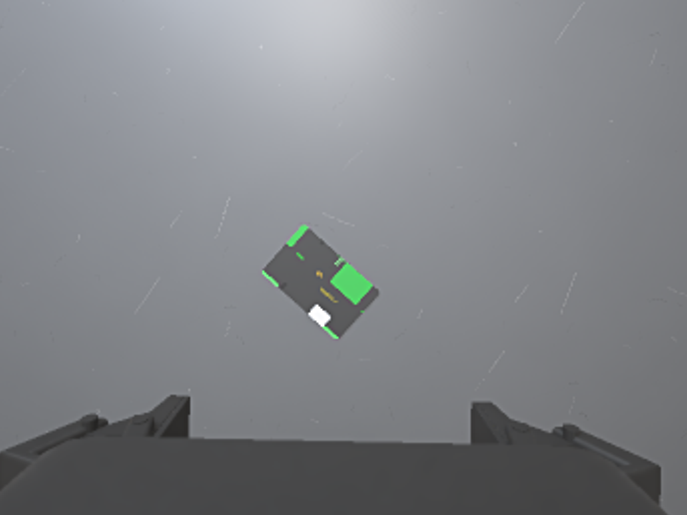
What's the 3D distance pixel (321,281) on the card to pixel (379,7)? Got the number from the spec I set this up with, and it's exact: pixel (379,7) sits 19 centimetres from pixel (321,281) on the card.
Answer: Straight line: 19 centimetres.
